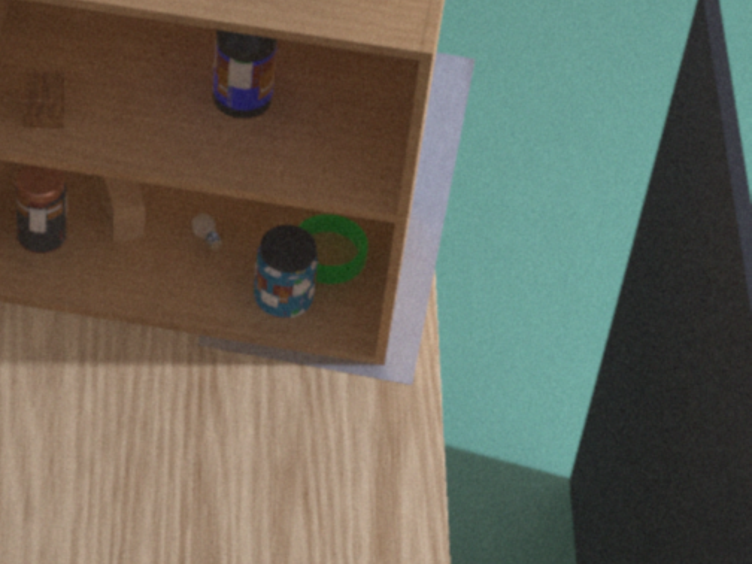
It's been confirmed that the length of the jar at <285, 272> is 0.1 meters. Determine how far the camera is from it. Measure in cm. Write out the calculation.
True span ~ 10.0 cm (your figure)
Opposite edges: (282, 317), (290, 225)
Span in the image = sqrt((290 - 282)**2 + (317 - 225)**2) = 92 px
Focal length ~ 2500 px
Depth = focal length * true span / span in the image = 2500 * 10.0 / 92 = 271.7 cm
